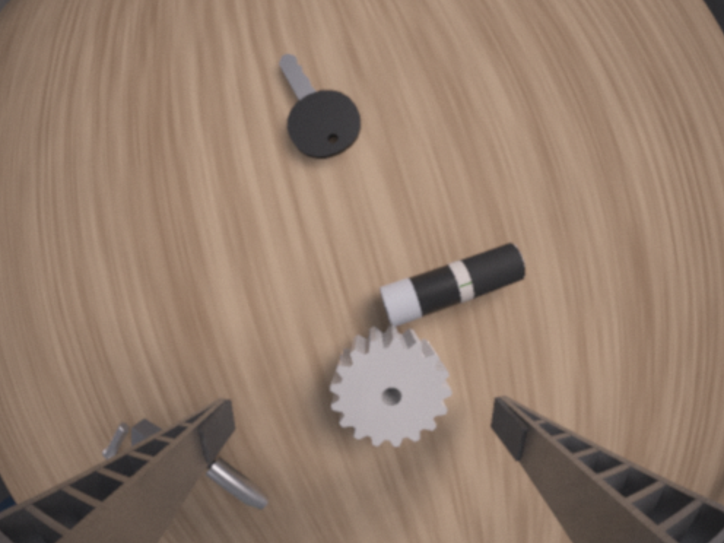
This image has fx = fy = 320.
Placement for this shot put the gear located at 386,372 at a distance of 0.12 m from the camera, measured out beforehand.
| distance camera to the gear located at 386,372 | 0.12 m. |
